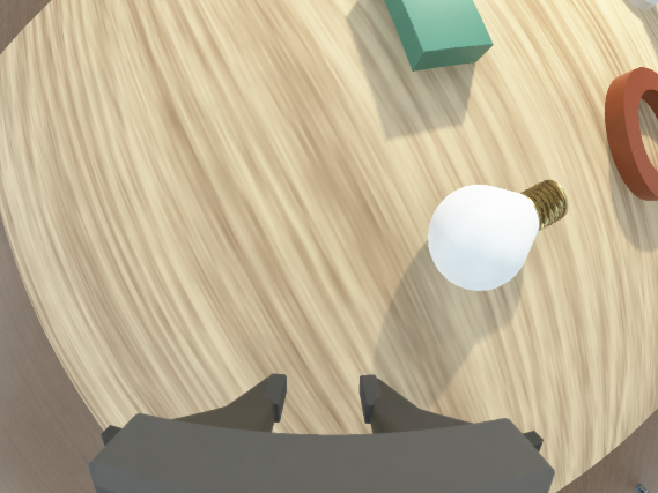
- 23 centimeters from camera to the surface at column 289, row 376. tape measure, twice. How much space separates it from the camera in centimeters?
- 23 centimeters.
